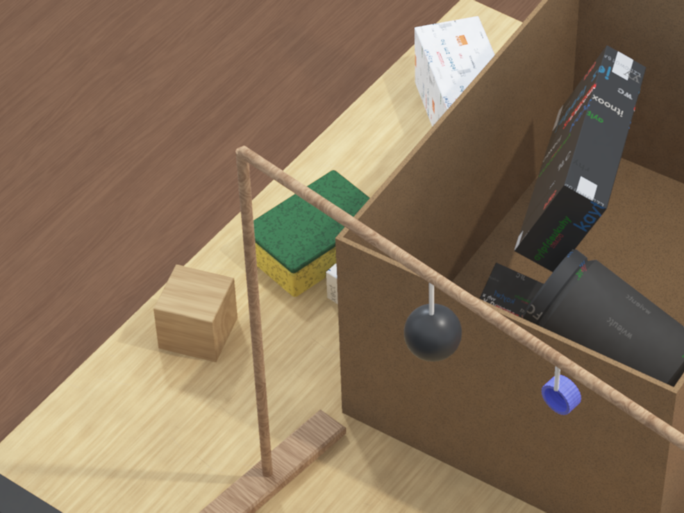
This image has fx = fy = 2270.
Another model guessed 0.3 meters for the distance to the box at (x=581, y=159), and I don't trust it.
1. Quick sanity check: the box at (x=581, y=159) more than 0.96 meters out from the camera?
Yes.
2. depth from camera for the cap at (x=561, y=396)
1.52 meters.
